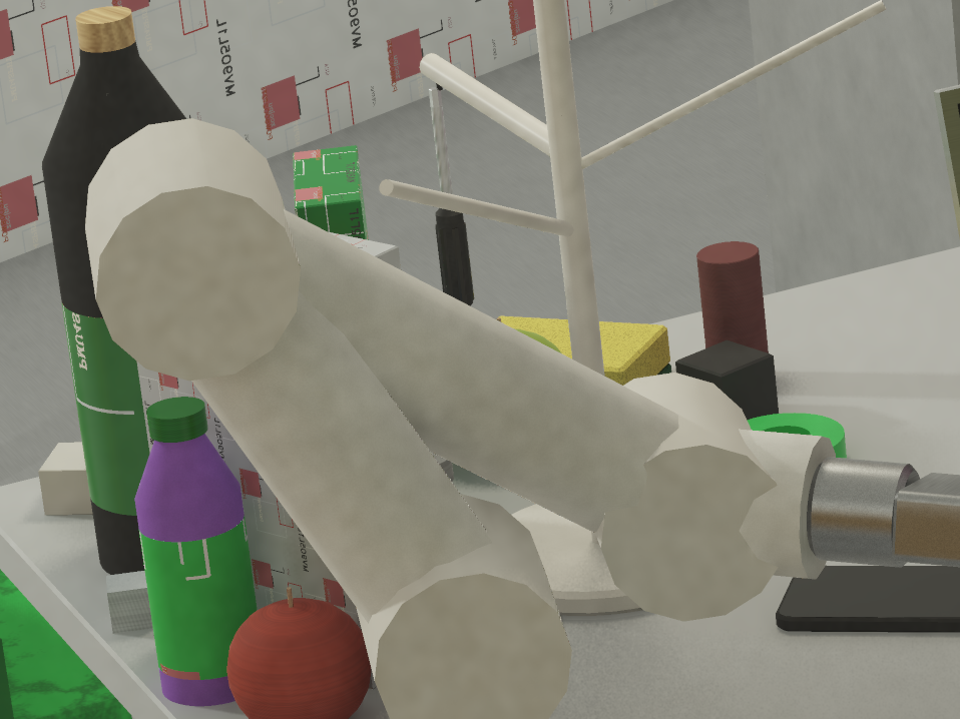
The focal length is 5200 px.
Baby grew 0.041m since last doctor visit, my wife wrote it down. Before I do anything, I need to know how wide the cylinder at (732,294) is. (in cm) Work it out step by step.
Distance ≈ 297.7 cm
Endpoints: (701, 301), (762, 296)
Size in the image = √((762 − 701)² + (301 − 296)²) = 61 px
Real size = distance × size in the image / focal length = 297.7 × 61 / 5200 = 3.5 cm
